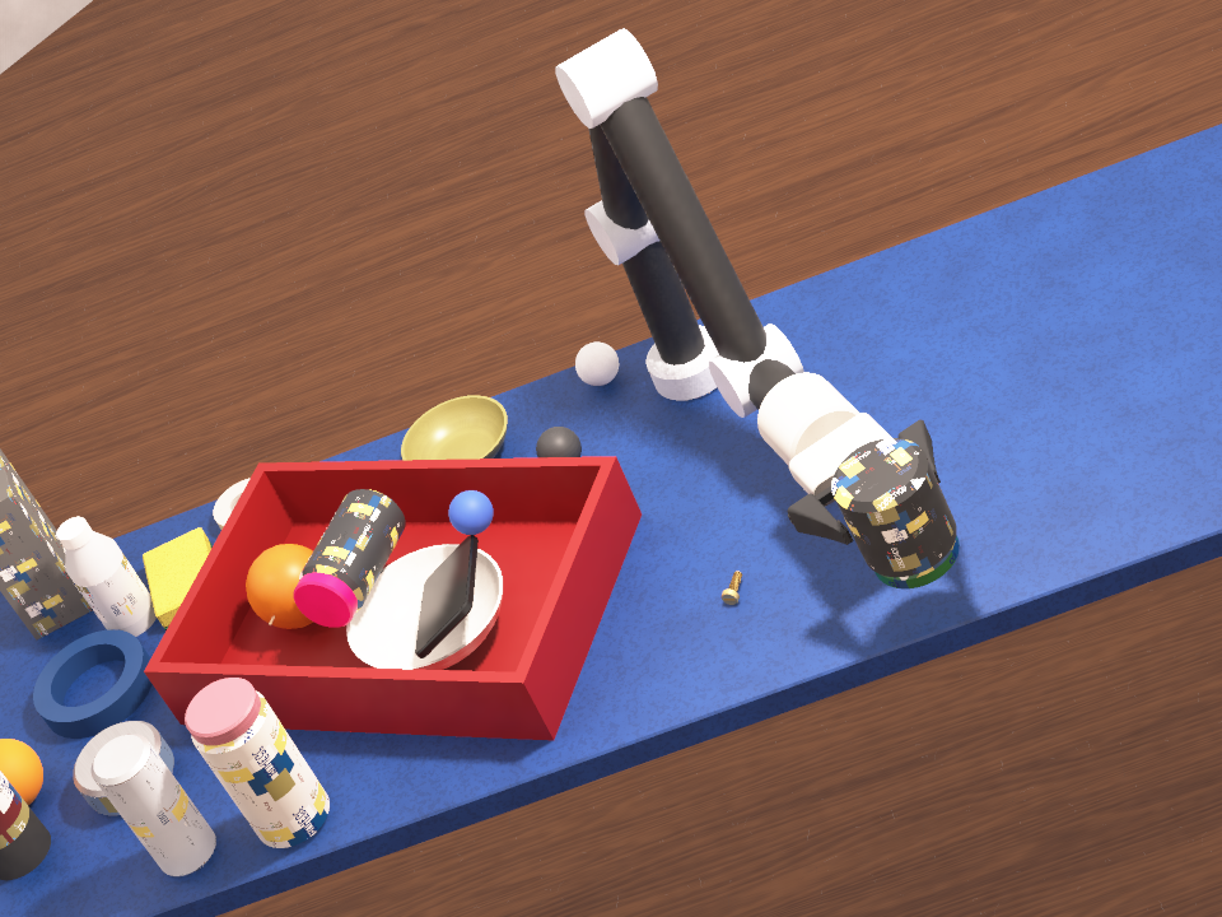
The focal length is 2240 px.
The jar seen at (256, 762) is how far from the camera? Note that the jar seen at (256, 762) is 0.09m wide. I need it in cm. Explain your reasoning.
True size ~ 9.0 cm (from the question)
Endpoints: (223, 785), (291, 740)
Size in pixels = sqrt((291 - 223)**2 + (785 - 740)**2) = 82 px
Distance = focal length * true size / size in pixels = 2240 * 9.0 / 82 = 245.9 cm
